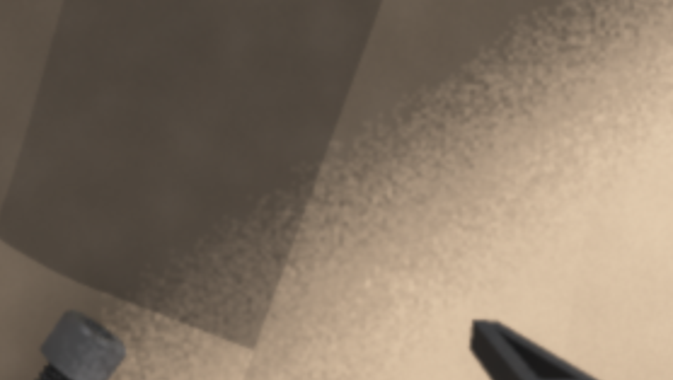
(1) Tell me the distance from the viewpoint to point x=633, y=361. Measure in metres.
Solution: Roughly 0.177 m.
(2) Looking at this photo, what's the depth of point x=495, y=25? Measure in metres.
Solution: Depth: 0.174 m.
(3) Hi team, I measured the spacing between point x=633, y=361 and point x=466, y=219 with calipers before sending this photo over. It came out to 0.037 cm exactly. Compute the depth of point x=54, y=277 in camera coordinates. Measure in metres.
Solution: Approximately 0.163 m.
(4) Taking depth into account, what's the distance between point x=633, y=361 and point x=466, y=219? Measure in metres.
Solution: About 0.037 m, going by the photo. Is 0.037 cm a typo?
